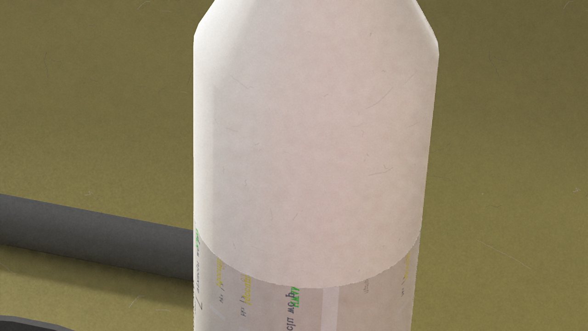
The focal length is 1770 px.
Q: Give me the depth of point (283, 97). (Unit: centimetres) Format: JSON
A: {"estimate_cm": 60}
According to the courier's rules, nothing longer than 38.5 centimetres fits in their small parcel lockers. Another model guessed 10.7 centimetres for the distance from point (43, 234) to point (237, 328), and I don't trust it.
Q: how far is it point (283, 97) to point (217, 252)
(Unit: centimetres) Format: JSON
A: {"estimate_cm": 8.5}
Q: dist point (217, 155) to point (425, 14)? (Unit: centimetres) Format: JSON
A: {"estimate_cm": 46.1}
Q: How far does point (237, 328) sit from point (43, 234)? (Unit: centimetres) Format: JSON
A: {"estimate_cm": 22.8}
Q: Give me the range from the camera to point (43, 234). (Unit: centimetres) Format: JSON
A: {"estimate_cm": 87.5}
